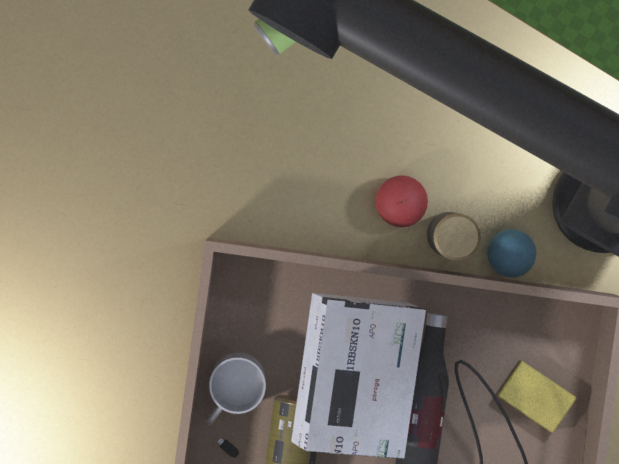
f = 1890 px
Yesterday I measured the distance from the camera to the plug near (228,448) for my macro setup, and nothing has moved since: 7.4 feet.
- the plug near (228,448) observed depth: 7.4 feet
